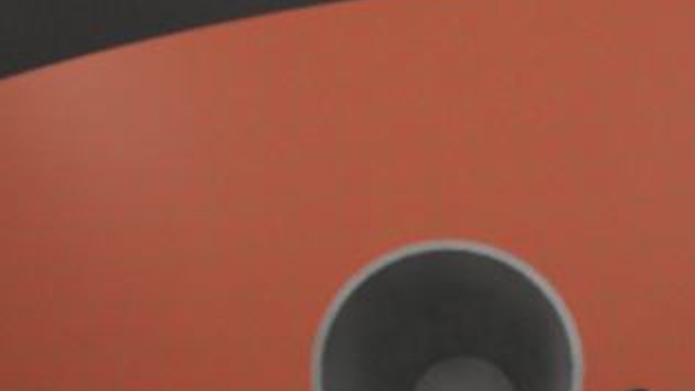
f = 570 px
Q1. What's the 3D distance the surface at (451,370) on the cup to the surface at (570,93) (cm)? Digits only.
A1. 18.1

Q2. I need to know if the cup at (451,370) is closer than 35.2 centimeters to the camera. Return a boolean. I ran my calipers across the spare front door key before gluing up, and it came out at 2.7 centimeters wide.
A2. true

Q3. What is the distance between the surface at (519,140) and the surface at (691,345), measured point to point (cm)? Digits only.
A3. 15.1

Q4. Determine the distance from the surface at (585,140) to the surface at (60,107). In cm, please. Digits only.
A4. 39.1

